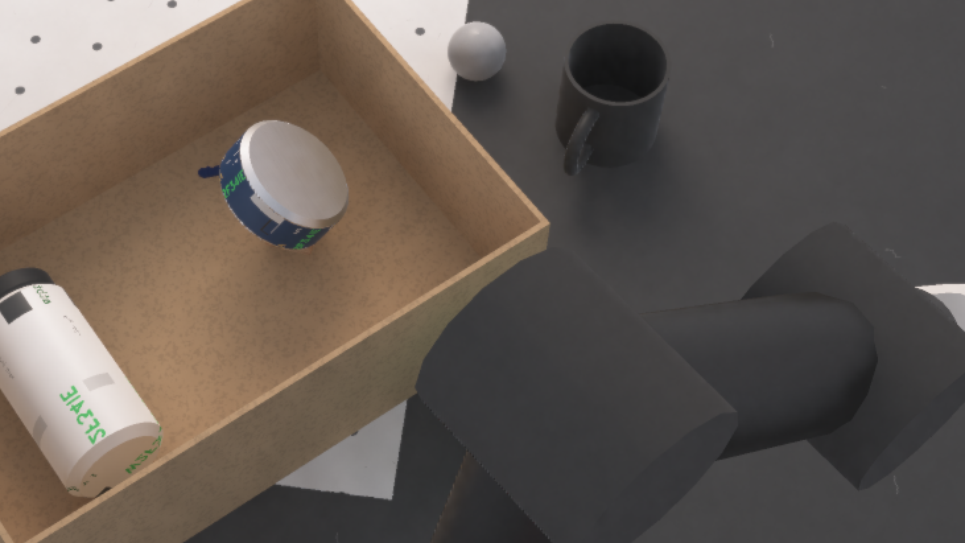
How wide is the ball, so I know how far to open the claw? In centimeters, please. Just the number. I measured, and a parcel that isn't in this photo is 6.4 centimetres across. 4.1
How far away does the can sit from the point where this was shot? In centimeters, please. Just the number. 112.8
